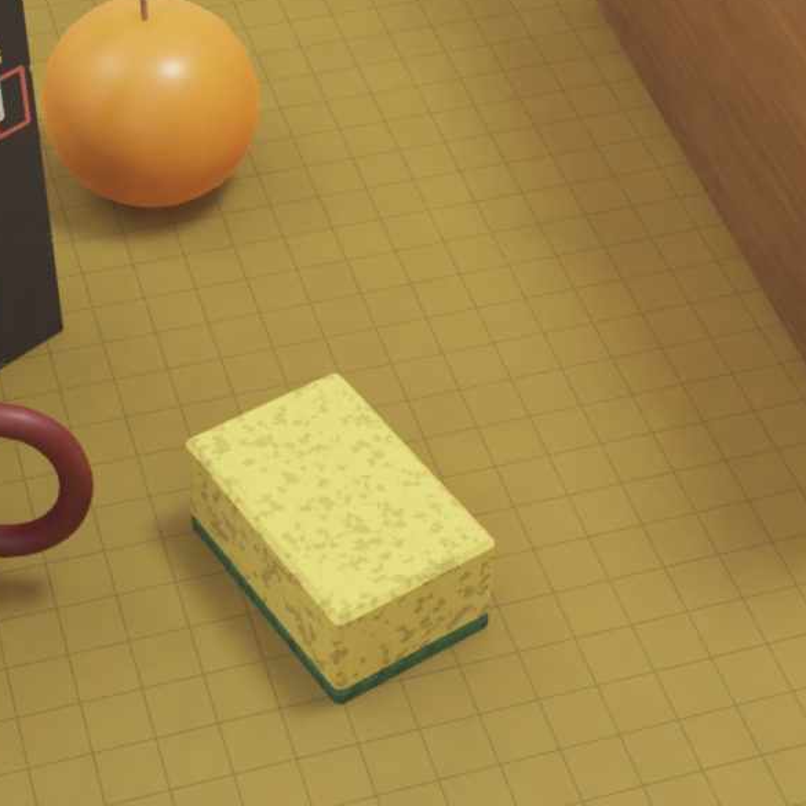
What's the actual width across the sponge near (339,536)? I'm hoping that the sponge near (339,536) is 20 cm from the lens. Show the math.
Depth ≈ 63.6 cm
Endpoints: (246, 414), (438, 652)
Size in the image = √((438 − 246)² + (652 − 414)²) = 306 px
Focal length ≈ 2110 px
Real size = depth × size in the image / focal length = 63.6 × 306 / 2110 = 9.2 cm
